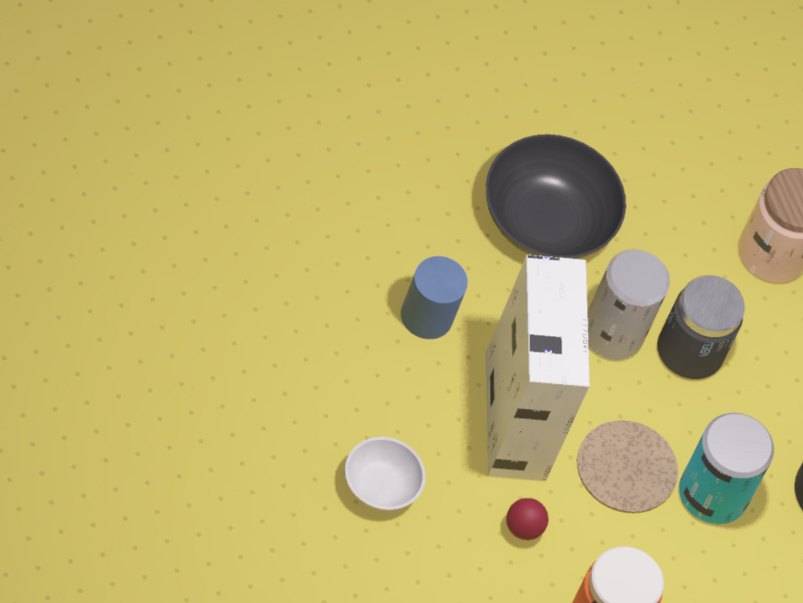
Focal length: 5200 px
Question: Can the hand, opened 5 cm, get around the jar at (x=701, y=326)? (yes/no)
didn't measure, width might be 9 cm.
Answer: No.

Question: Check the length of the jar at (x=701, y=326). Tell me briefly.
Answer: It comes to about 11 cm.

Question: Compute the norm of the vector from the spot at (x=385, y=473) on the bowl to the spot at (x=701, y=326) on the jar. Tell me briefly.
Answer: Straight line: 35 cm.

